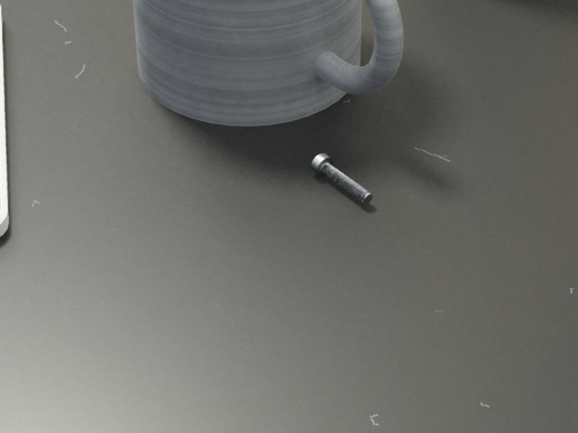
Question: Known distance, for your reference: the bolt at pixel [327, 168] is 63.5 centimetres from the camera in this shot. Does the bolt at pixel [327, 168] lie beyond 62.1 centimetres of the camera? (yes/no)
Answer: yes

